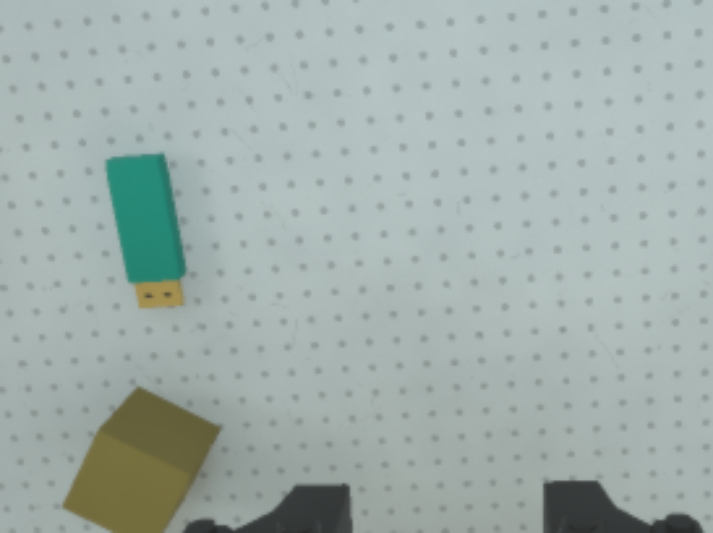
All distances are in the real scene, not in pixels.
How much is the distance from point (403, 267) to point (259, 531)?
Around 15.5 cm
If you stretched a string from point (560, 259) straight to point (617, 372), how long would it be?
Around 4.3 cm
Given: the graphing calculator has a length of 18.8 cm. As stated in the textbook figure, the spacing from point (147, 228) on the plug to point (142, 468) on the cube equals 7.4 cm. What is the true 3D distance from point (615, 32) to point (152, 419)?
Around 19 cm
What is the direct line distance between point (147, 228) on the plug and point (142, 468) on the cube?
7.4 cm
